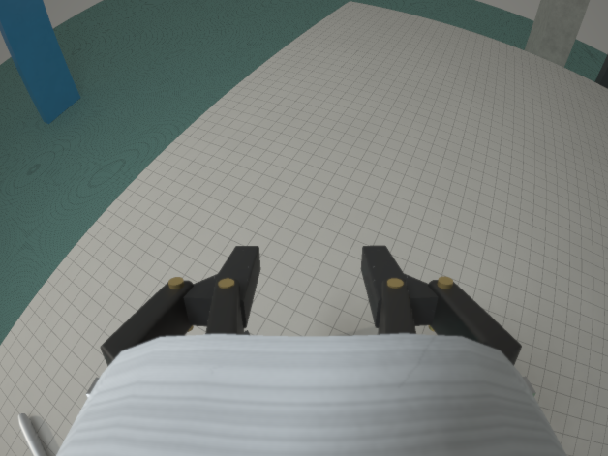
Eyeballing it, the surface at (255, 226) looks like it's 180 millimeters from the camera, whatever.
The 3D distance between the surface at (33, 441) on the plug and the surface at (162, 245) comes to 178 millimeters.
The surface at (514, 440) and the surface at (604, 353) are 273 millimeters apart.
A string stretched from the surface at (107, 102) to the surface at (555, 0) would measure 2814 millimeters.
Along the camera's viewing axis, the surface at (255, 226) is 268 millimeters out.
